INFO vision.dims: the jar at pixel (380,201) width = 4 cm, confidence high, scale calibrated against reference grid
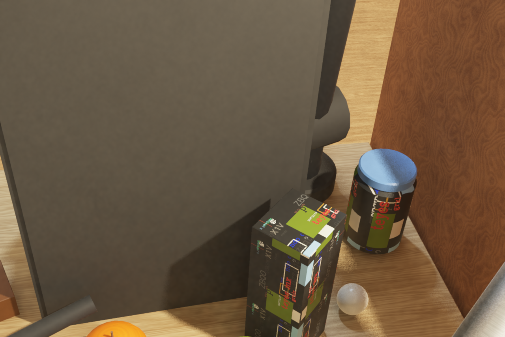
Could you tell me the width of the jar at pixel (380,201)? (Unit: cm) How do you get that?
True size = 4.0 cm, as given
Answer: 4.0 cm
